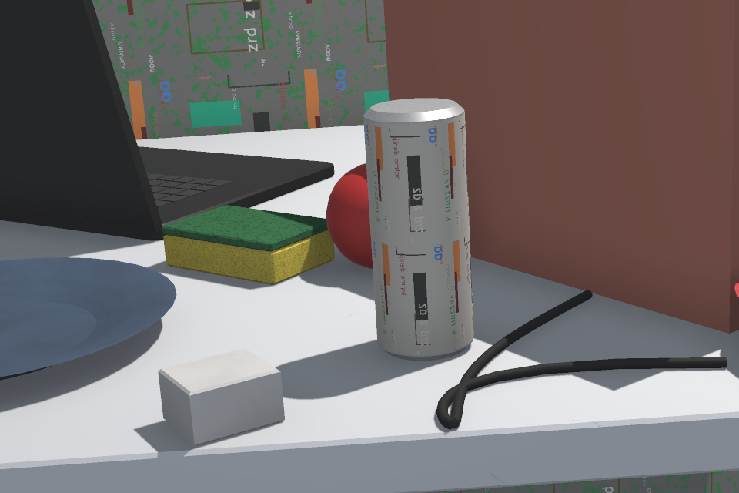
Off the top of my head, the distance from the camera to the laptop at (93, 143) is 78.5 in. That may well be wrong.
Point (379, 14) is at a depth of 52.3 in.
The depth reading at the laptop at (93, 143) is 36.4 in.
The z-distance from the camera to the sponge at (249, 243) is 32.3 in.
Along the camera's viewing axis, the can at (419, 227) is 25.5 in out.
